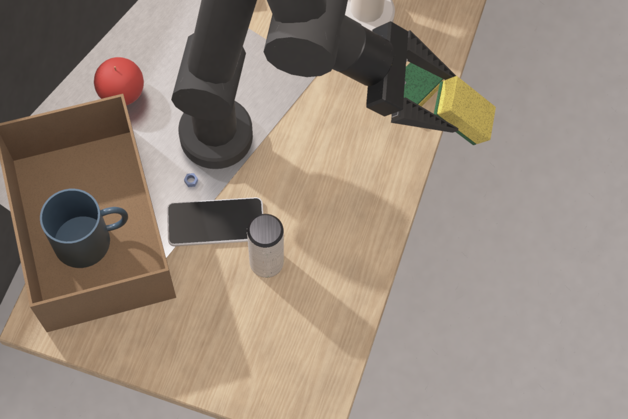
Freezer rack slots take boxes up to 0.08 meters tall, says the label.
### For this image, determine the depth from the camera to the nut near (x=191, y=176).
Approx. 1.77 meters.

